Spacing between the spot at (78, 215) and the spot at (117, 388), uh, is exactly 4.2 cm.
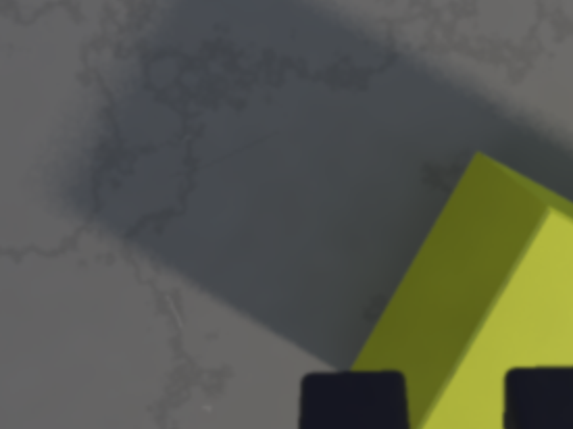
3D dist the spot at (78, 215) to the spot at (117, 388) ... 4.2 cm.
